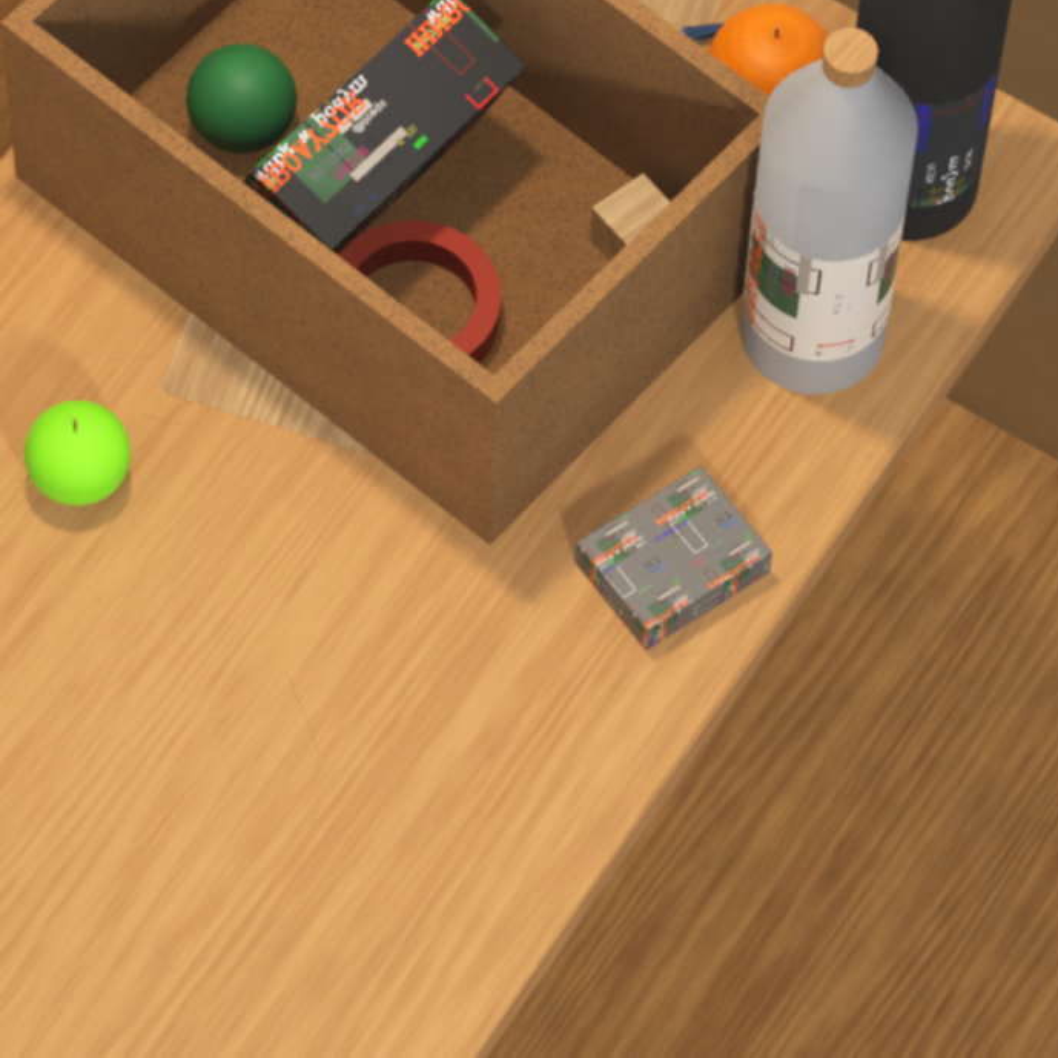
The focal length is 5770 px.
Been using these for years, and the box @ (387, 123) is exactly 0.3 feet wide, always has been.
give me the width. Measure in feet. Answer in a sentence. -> In reality, the box @ (387, 123) is 0.3 feet wide.
